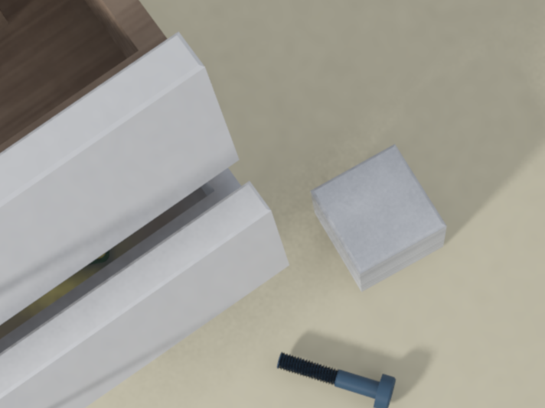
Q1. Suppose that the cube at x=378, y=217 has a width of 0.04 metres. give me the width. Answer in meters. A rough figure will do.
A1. 0.04 metres, going by the figure you gave.

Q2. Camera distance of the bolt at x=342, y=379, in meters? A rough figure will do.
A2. 0.52 metres from the camera.

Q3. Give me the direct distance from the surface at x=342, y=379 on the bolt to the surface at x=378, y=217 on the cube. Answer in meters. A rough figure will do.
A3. Straight line: 0.07 metres.

